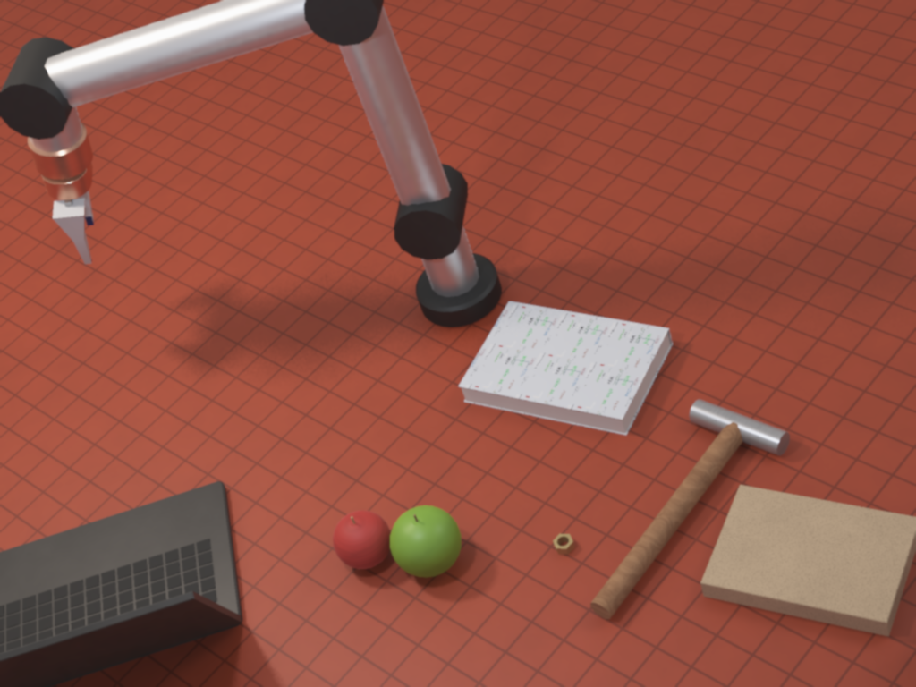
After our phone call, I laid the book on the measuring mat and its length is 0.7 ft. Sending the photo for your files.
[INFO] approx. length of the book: 0.7 ft
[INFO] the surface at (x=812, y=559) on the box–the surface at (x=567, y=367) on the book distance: 1.3 ft
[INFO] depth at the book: 6.4 ft
